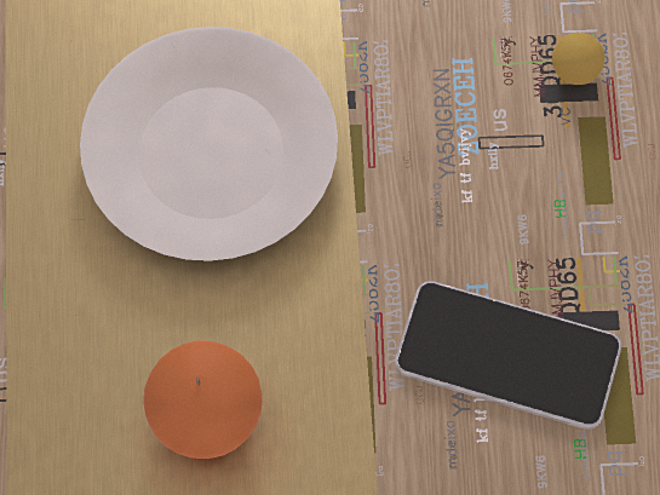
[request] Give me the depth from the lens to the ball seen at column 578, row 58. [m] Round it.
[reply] 1.4 meters.
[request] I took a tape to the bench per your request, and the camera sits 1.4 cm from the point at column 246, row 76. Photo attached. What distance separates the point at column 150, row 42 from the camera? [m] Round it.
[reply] 1.4 meters.
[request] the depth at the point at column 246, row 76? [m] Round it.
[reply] About 1.4 meters, going by the photo. Is 1.4 cm a typo?
